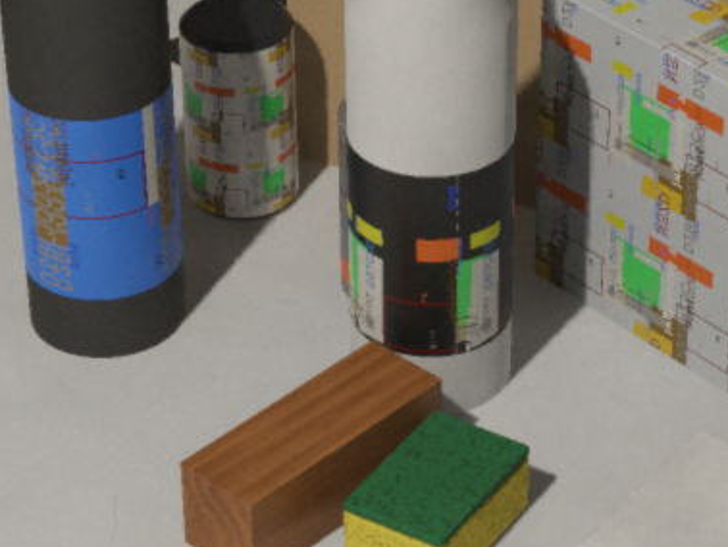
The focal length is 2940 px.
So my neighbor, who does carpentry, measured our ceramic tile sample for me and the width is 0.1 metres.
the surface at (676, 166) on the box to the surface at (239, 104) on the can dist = 0.27 metres
